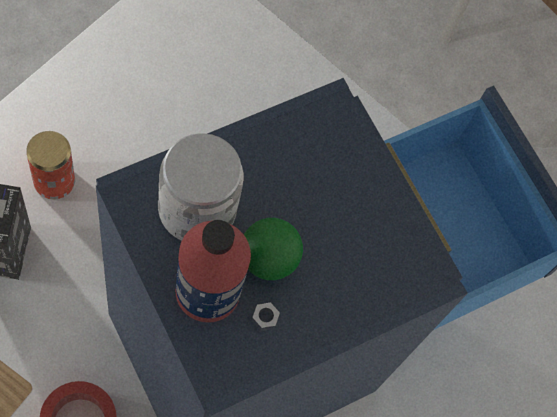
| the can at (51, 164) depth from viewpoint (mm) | 1632 |
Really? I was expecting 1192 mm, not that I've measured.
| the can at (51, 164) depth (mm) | 1632 |
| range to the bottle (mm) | 1040 |
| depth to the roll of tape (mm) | 1599 |
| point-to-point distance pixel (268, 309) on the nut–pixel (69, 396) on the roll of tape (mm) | 539 |
